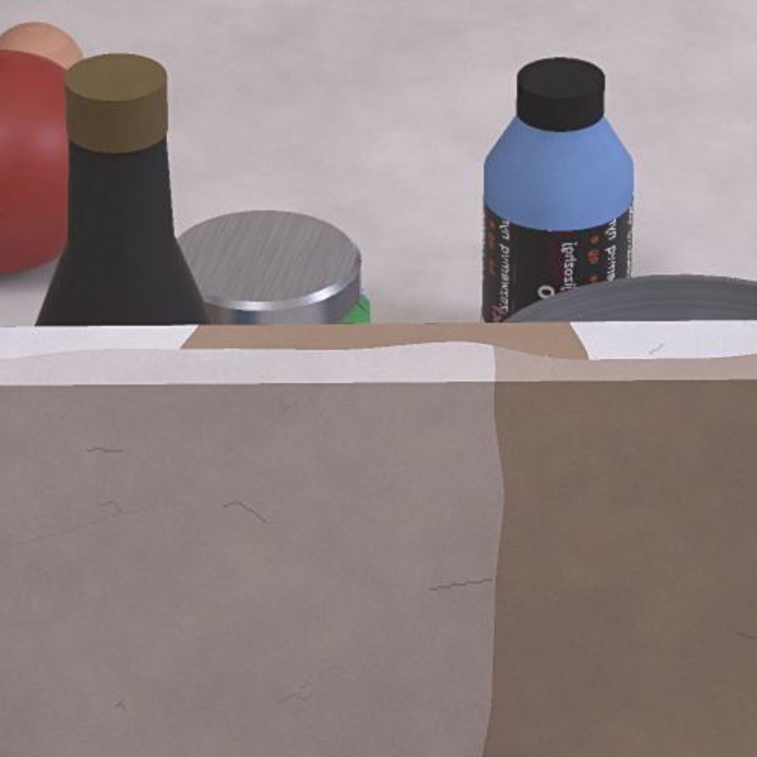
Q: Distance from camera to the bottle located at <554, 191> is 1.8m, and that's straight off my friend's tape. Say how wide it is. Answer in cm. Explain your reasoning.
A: Depth = 180.0 cm, as given
Opposite edges: (484, 190), (633, 190)
Apparent size = 633 - 484 = 149 px
Focal length: about 4920 px
Real size = depth * apparent size / focal length = 180.0 * 149 / 4920 = 5.5 cm
